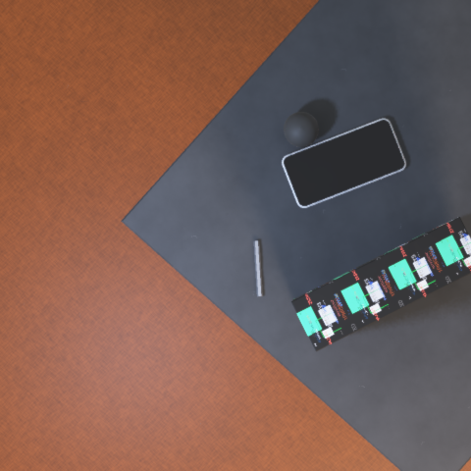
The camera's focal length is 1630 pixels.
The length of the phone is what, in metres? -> 0.14 metres.
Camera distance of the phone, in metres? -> 2 metres.
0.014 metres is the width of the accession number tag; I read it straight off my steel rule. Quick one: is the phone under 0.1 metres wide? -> Yes.
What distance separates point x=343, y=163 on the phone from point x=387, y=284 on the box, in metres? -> 0.31 metres.
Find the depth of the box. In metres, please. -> 1.72 metres.
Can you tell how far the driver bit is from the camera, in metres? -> 1.99 metres.
